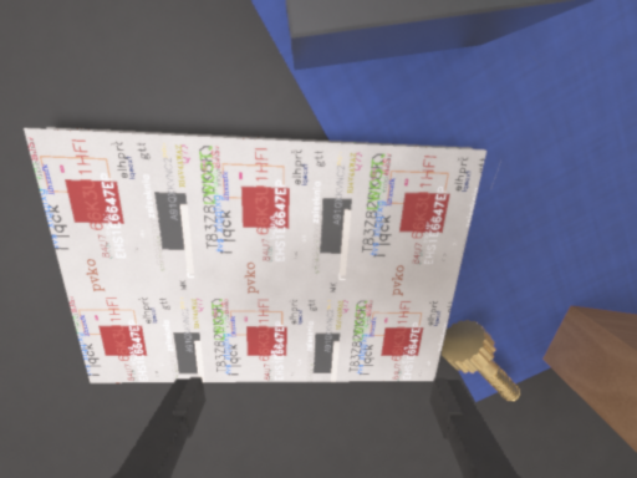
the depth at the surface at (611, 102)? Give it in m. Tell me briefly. 0.159 metres from the camera.
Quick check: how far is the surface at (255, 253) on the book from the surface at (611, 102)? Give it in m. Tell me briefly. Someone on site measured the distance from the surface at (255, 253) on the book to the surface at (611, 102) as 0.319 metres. Straight line: 0.319 metres.
